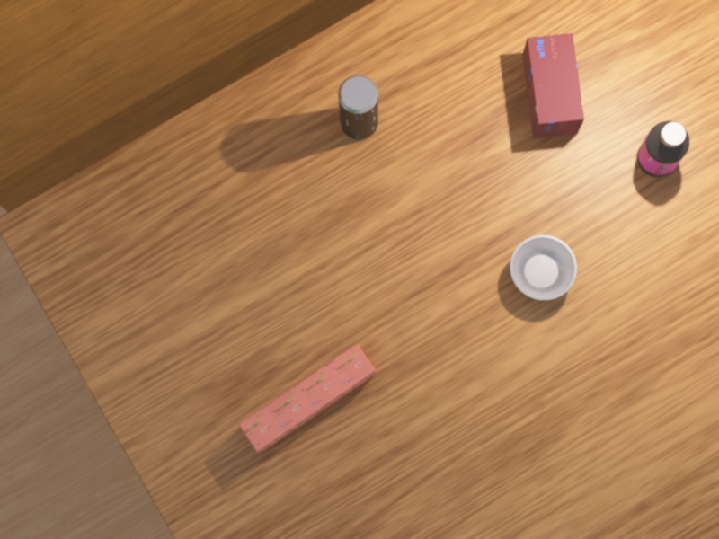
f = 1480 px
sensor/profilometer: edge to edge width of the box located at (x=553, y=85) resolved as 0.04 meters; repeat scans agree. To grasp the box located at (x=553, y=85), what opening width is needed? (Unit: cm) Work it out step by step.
Real size = 4.0 cm (given)
No estimate is needed, so the answer is 4.0 cm.
